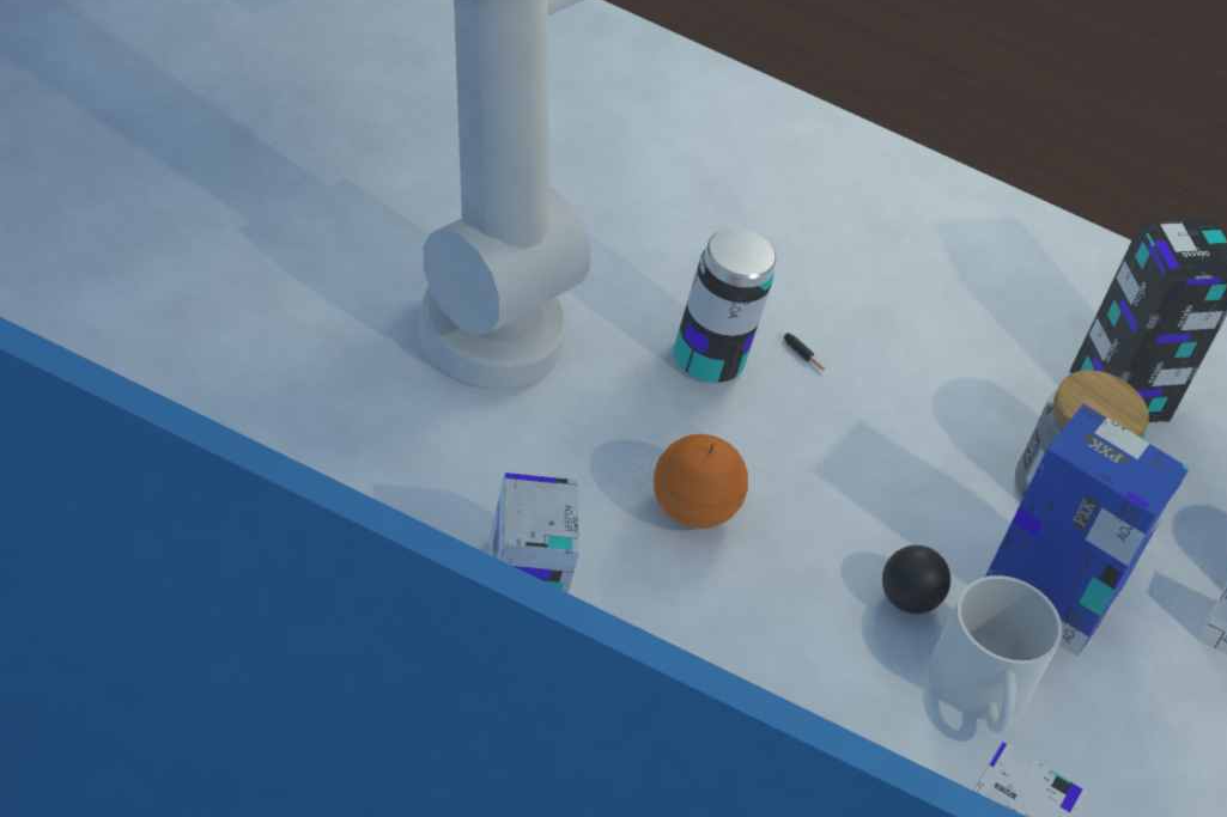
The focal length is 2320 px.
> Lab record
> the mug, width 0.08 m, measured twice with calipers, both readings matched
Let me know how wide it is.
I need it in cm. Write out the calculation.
Real size = 8.0 cm (from the question)
There's nothing to calculate: the width is 8.0 cm.
